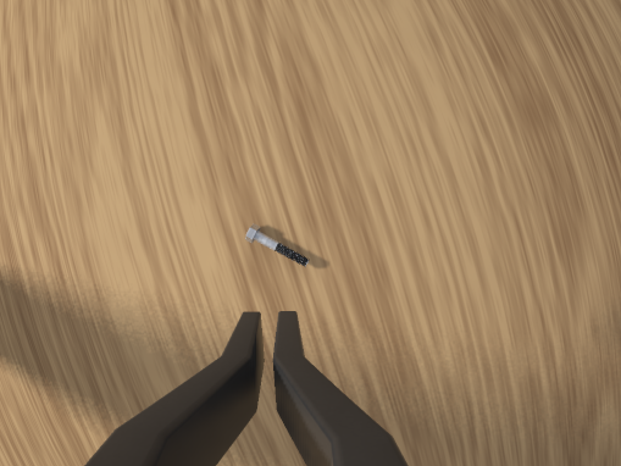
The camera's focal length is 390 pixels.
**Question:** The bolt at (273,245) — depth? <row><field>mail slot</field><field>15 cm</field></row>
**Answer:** 21.7 cm

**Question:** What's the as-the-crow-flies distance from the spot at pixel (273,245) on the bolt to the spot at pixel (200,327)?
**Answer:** 7 cm

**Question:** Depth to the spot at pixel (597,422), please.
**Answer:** 20.6 cm

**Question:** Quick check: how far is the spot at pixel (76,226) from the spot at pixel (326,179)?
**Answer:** 17.4 cm

